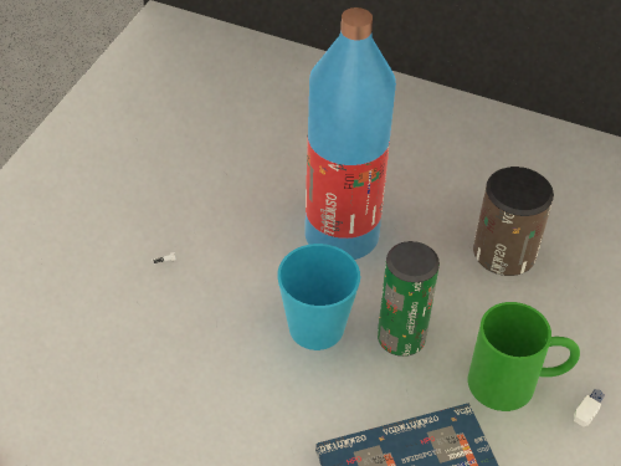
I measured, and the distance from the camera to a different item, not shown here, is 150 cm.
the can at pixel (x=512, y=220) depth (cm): 115
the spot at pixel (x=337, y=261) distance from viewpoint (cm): 113
